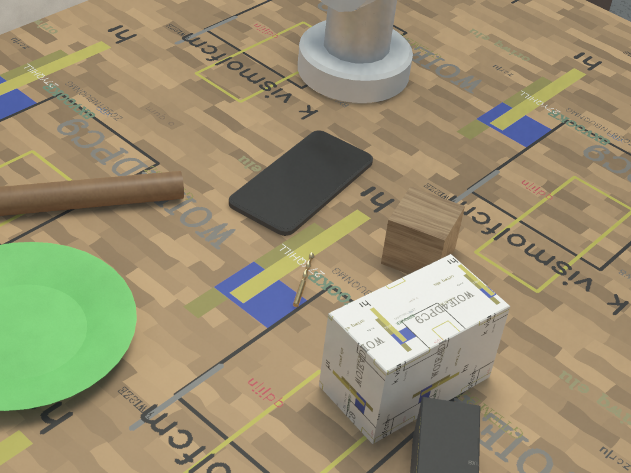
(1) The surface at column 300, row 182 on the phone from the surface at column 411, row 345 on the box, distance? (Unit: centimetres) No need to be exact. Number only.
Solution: 28
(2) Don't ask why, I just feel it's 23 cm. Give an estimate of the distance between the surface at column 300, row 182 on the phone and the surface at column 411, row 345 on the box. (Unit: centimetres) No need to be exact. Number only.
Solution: 28
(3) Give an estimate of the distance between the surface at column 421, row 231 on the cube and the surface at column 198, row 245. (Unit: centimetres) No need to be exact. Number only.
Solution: 19
